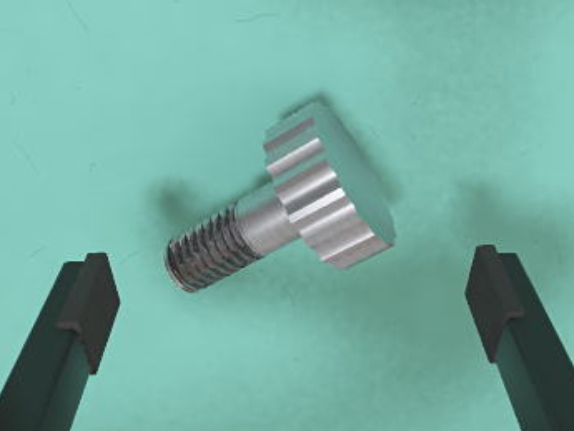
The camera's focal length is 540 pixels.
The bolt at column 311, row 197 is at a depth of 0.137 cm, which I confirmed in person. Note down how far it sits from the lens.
It looks closer to 0.137 metres, so I'd double-check that 0.137 cm.

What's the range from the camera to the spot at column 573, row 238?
~0.206 metres

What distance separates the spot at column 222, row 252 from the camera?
~0.164 metres

